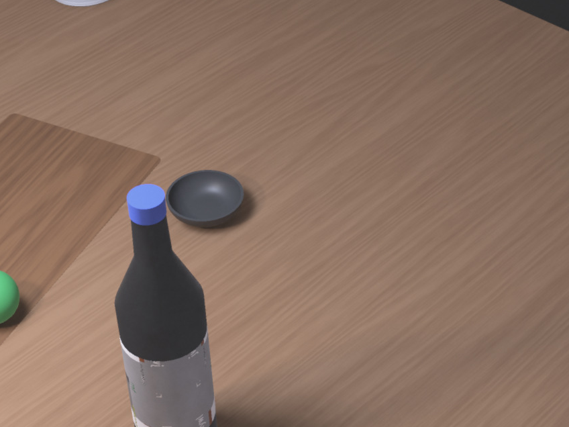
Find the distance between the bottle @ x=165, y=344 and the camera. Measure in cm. 110.3
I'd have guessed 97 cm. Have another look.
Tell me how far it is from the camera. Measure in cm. 110.3
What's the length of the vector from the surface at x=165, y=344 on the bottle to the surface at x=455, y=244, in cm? 43.9
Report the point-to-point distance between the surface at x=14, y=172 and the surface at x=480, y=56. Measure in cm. 59.8
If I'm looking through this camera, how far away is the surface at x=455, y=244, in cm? 143.1
